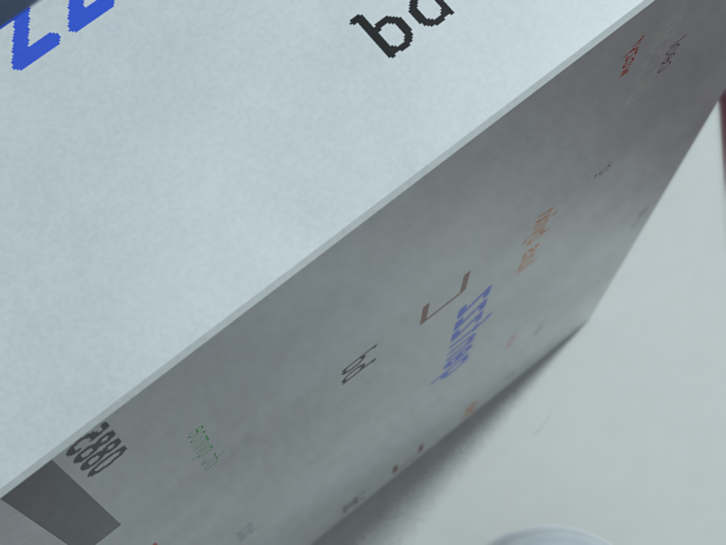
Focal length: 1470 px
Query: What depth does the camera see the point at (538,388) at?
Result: 48 cm
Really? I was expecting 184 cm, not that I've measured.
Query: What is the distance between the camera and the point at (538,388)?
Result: 48 cm
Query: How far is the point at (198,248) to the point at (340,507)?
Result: 25 cm
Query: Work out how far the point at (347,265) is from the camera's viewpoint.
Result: 22 cm
